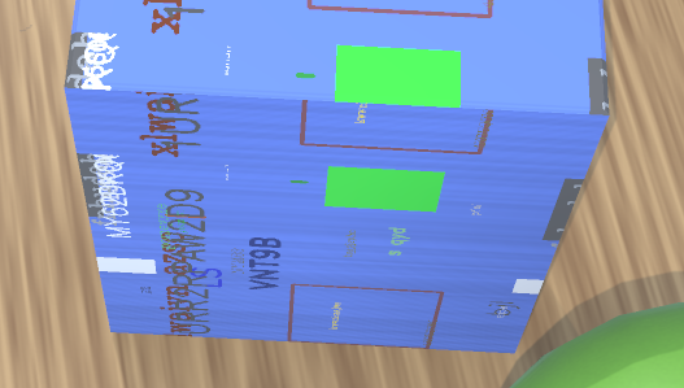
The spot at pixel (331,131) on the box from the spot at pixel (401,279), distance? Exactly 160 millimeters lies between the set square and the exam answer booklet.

51 millimeters

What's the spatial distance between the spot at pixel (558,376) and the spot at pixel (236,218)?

57 millimeters

